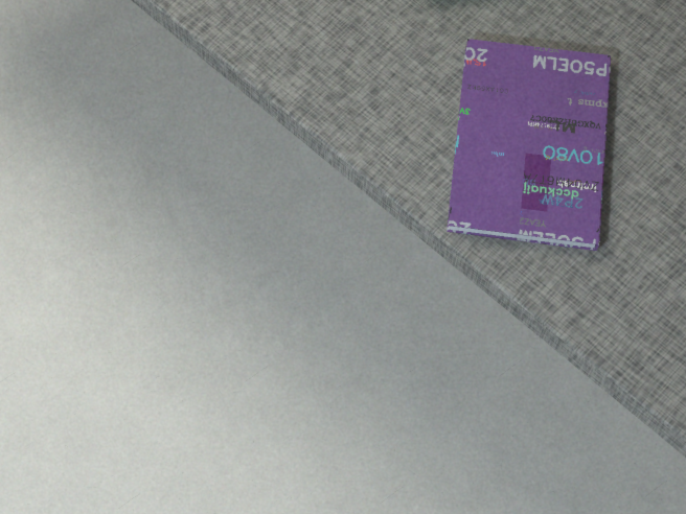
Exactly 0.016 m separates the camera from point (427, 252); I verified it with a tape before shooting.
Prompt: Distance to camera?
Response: I think there's been a mix-up: it looks like 2.1 m, not 0.016 m.

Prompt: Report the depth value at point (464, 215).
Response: Approximately 1.39 m.

